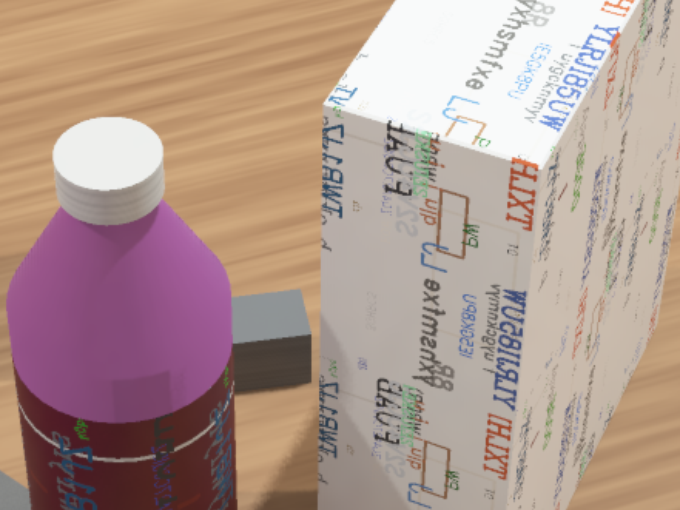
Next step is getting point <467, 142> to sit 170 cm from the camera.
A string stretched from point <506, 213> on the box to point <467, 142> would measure 2.3 cm.
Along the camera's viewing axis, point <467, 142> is 58.5 cm out.
